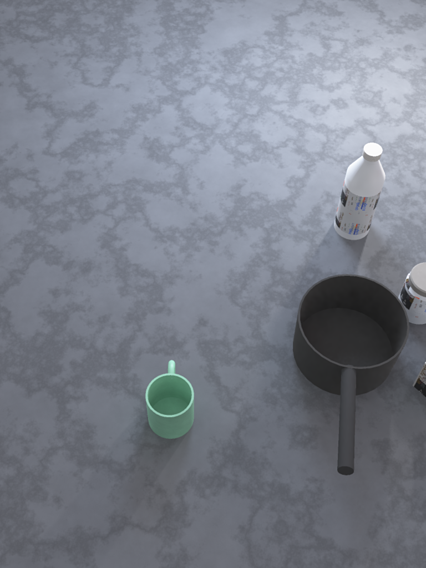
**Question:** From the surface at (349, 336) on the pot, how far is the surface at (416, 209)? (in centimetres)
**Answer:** 32

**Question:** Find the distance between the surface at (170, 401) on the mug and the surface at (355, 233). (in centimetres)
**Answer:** 46

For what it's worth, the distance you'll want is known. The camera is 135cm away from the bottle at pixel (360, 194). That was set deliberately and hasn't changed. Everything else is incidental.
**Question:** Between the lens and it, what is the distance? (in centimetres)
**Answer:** 135

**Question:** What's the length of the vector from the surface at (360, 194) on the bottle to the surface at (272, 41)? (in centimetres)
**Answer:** 64

